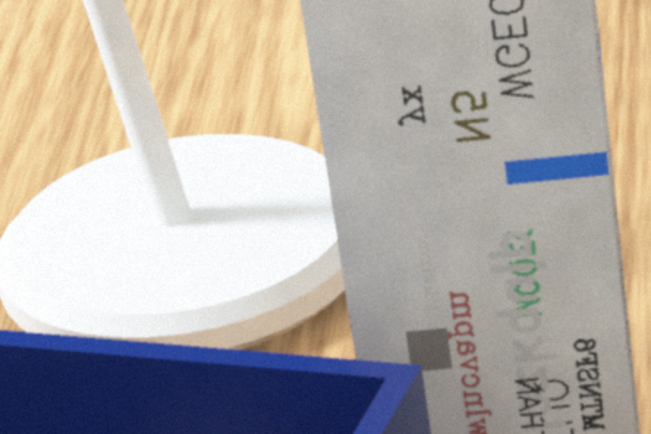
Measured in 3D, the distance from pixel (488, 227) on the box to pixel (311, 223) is 25 centimeters.
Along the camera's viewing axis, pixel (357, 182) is 74 centimeters out.
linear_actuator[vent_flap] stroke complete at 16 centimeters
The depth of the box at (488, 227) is 74 centimeters.
